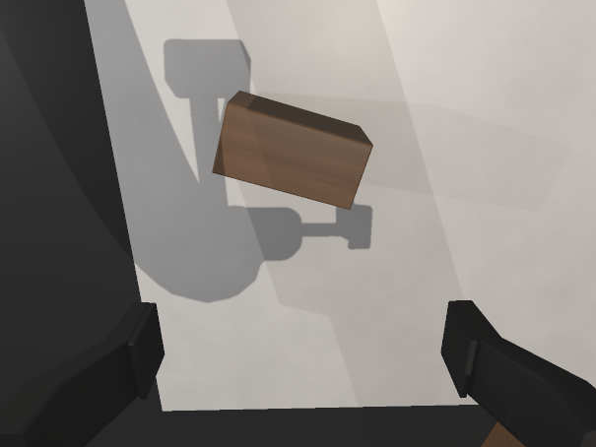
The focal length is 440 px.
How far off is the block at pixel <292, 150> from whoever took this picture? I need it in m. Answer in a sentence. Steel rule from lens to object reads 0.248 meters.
That's 0.248 metres.
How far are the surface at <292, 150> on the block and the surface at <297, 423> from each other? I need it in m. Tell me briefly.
0.283 metres
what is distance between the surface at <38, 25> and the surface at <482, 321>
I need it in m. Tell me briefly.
0.304 metres
